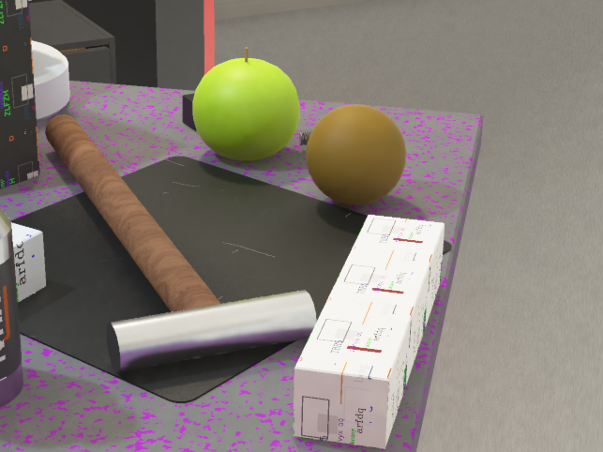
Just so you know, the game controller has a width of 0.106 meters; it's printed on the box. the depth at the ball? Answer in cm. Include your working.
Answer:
True size ~ 6.5 cm
Edges: (320, 119), (391, 190)
Size in pixels = sqrt((391 - 320)**2 + (190 - 119)**2) = 100 px
Focal length ~ 1440 px
Depth = focal length * true size / size in pixels = 1440 * 6.5 / 100 = 93.6 cm
